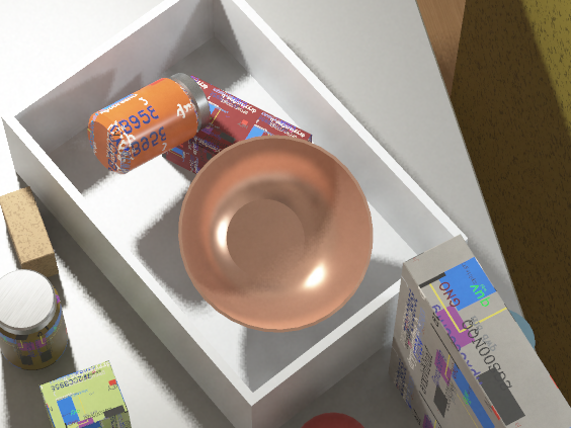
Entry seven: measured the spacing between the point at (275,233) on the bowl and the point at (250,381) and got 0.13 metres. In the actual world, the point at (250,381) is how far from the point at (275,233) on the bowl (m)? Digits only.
0.13
